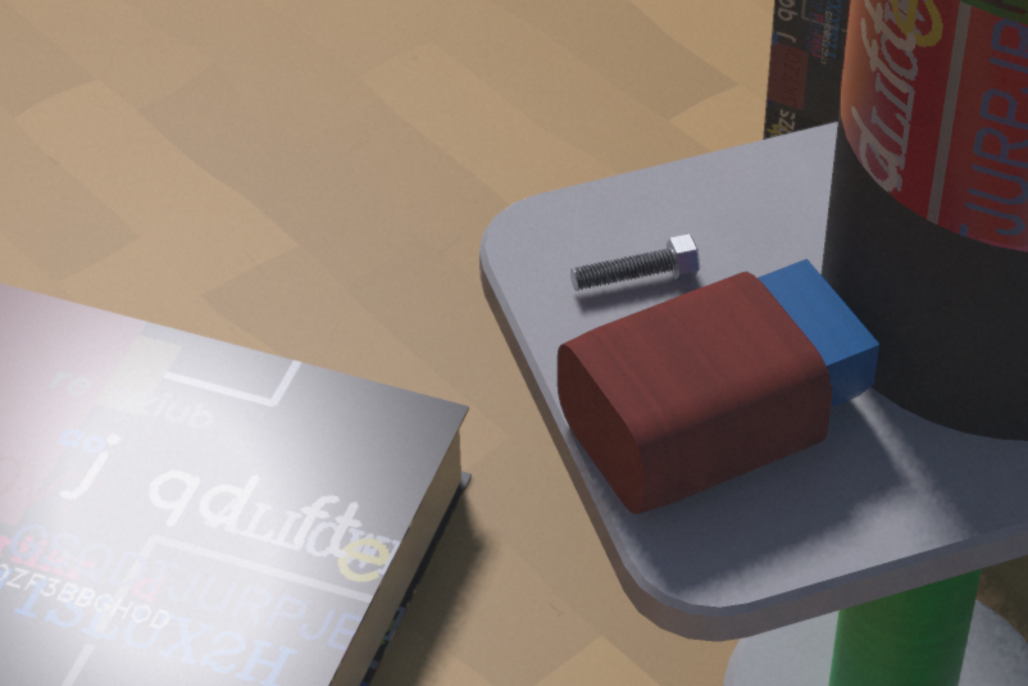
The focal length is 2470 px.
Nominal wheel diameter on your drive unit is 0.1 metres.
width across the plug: 0.03 metres.
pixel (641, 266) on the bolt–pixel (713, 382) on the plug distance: 0.04 metres.
